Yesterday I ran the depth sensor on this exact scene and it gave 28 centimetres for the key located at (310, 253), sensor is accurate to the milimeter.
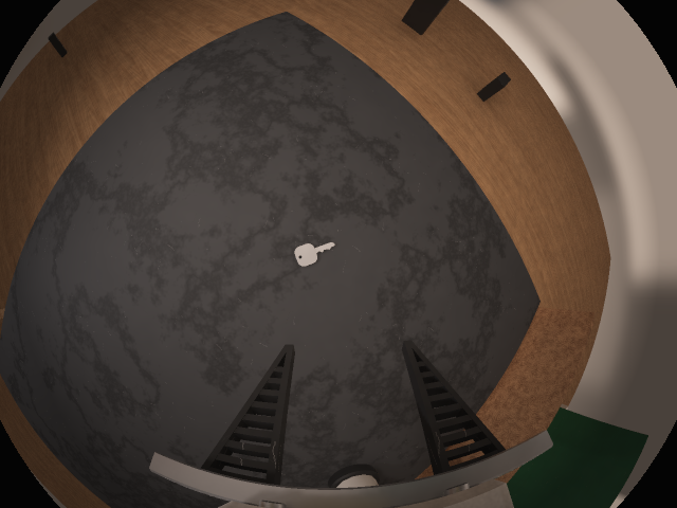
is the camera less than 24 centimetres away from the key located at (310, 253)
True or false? False
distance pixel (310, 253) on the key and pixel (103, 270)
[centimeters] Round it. 30
